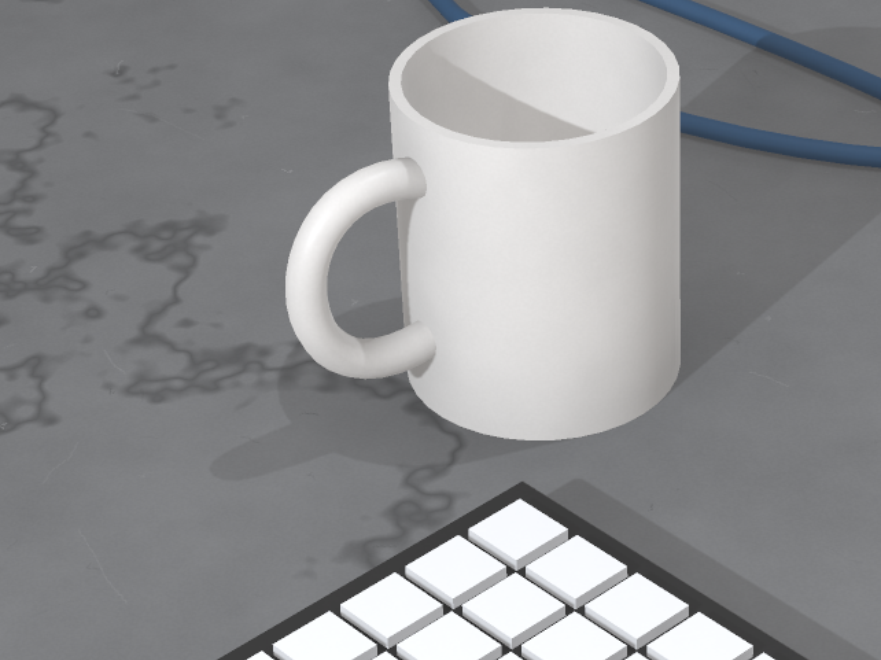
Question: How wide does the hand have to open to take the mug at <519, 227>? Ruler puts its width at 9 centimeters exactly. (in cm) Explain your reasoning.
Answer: Real size ≈ 9.0 cm (given)
So the width is 9.0 cm.
